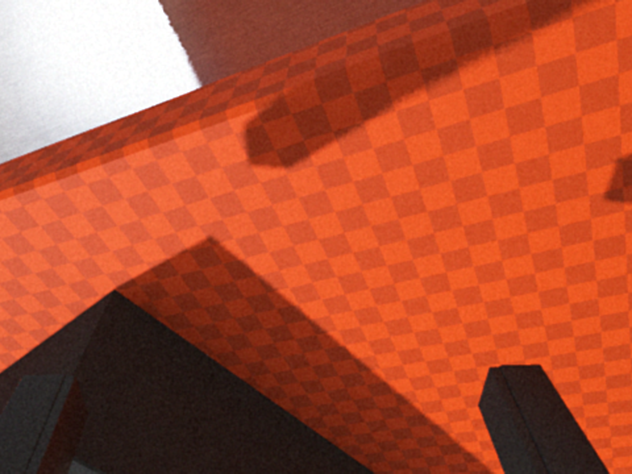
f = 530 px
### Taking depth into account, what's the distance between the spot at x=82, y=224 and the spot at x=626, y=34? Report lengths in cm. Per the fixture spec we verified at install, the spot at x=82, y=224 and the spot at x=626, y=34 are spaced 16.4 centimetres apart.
16.4 cm

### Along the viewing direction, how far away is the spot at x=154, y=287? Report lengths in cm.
About 19.3 cm

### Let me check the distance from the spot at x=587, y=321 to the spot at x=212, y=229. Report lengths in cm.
About 13.3 cm

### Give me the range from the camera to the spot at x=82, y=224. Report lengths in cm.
About 17.6 cm

